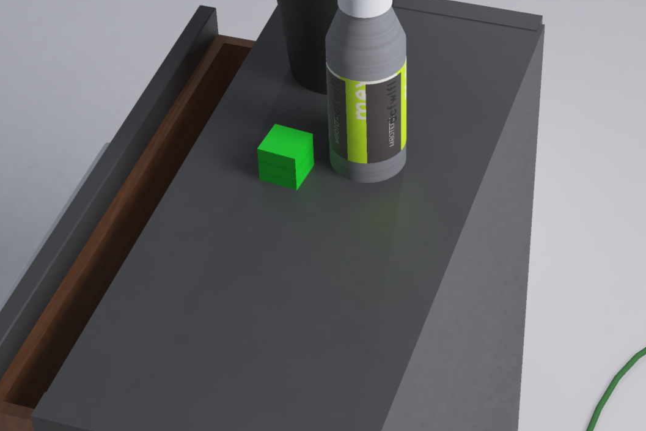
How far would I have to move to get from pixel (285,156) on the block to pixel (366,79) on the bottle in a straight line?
7.1cm

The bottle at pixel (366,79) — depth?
95.8cm

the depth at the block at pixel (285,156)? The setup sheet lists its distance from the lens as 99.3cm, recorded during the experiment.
99.3cm

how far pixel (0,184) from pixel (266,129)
66.9cm

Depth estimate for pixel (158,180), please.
111.2cm

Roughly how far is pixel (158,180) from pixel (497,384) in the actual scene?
29.4cm

